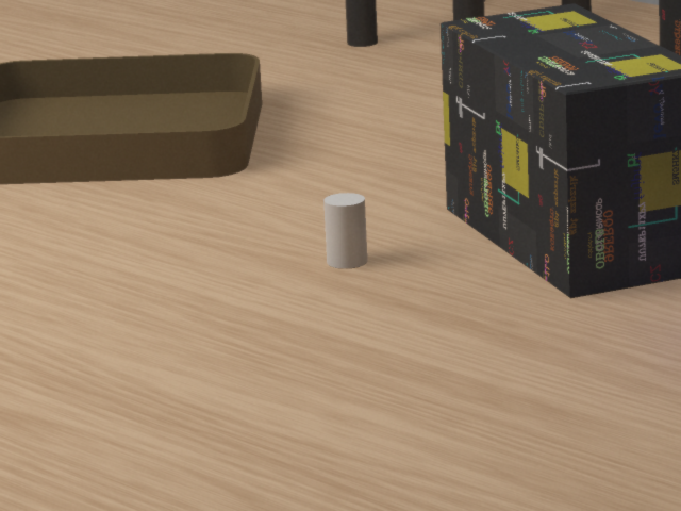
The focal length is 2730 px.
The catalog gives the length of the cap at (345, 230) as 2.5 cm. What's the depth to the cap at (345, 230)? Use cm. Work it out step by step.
Actual size = 2.5 cm (as stated)
Edge pixels: (343, 193), (347, 268)
Size in the image = sqrt((347 - 343)^2 + (268 - 193)^2) = 75 px
Depth = focal length * actual size / size in the image = 2730 * 2.5 / 75 = 91.0 cm
